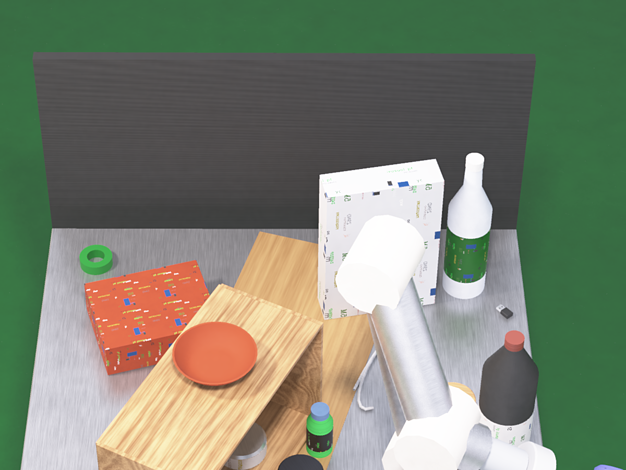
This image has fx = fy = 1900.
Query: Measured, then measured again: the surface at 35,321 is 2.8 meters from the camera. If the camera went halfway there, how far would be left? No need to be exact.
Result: 1.4 meters
